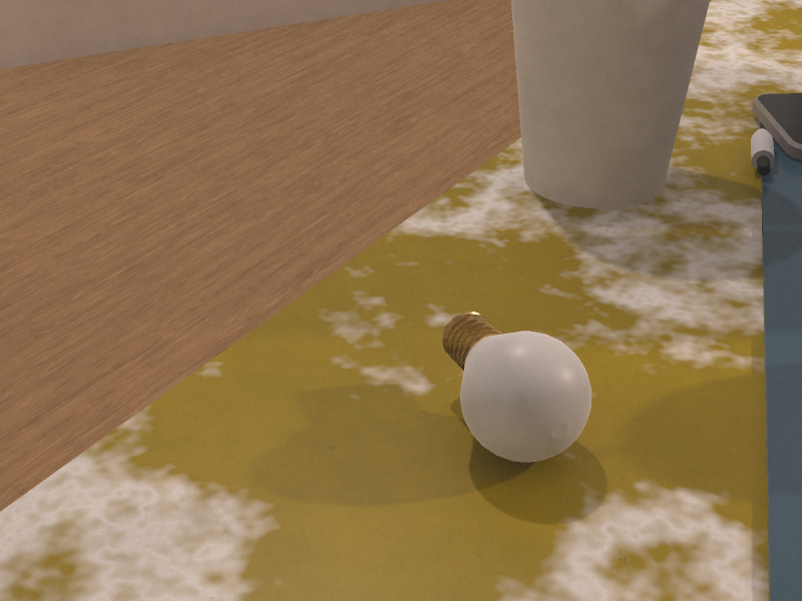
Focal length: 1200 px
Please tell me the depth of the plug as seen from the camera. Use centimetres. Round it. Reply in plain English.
Relative to the camera, the plug sits at a depth of 53 centimeters.
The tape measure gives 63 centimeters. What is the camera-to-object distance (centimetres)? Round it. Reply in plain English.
Along the camera's viewing axis, the plug is 63 centimeters out.
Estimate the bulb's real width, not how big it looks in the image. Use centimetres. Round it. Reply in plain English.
In reality, the bulb is 4 centimeters wide.
